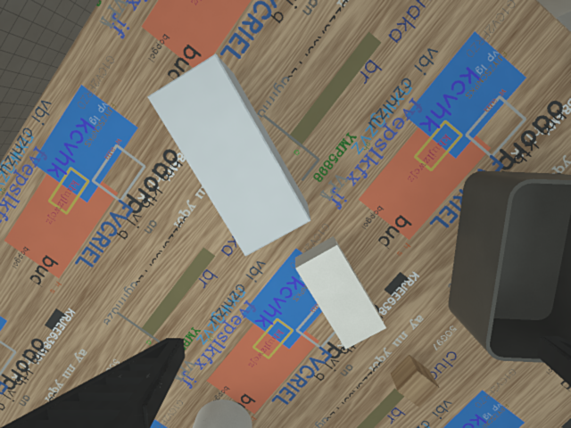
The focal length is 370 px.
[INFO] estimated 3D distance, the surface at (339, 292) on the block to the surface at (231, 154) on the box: 11.1 cm
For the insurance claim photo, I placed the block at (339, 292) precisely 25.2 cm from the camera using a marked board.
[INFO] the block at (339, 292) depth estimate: 25.2 cm
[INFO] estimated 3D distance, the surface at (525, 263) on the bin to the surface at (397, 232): 9.5 cm
